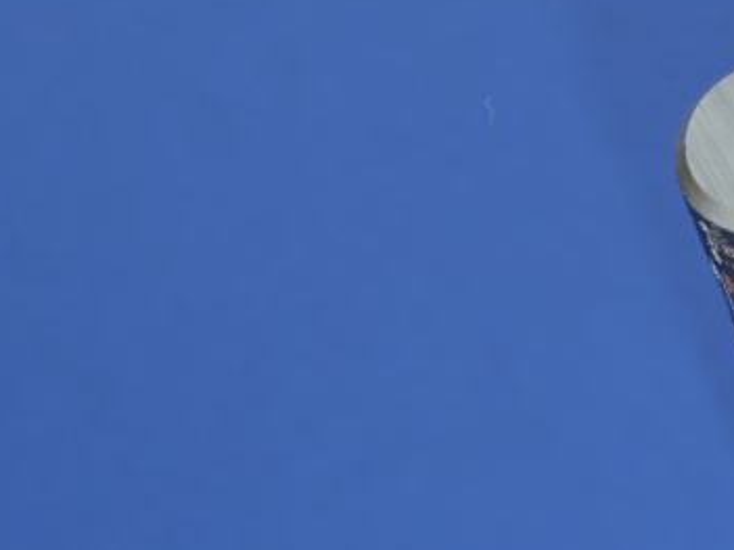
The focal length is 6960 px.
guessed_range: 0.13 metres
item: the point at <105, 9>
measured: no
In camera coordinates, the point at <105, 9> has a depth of 2.34 metres.
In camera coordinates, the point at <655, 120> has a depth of 2.27 metres.
